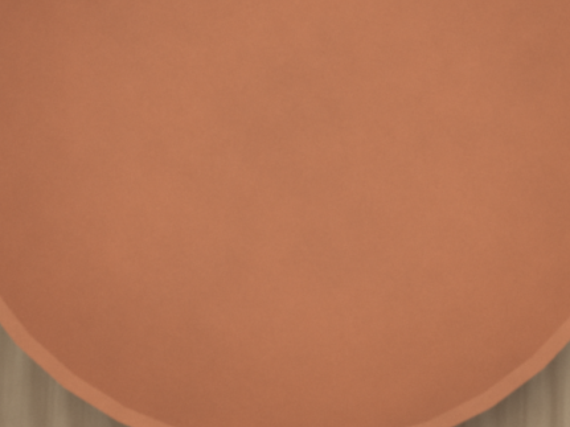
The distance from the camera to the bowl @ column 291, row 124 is 41.6 in.
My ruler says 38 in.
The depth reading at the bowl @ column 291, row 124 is 38 in.
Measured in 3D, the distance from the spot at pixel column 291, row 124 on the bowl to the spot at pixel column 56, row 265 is 1.9 in.
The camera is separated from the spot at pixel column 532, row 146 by 37.8 in.
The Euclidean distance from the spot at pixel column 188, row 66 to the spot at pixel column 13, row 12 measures 1.3 in.
